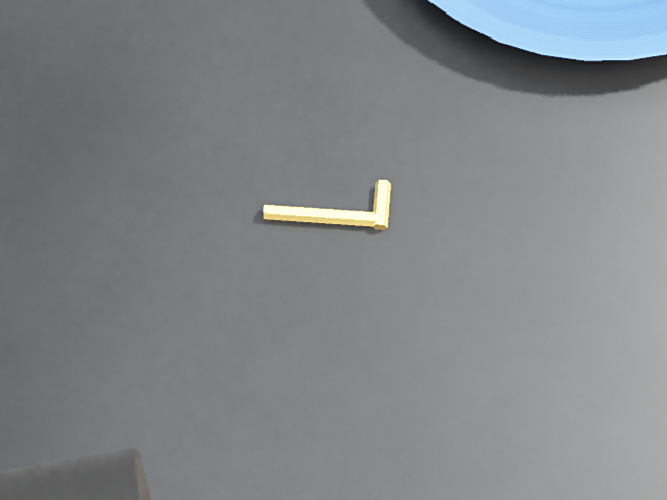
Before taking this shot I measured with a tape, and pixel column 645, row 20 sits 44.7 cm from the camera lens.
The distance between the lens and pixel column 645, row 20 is 44.7 cm.
